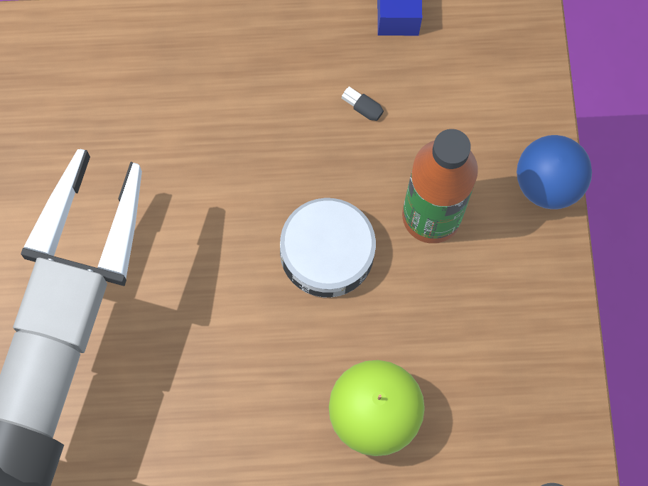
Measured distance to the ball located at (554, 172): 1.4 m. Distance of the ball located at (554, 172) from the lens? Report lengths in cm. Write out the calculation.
Distance = 140.0 cm, as given
Answer: 140.0 cm
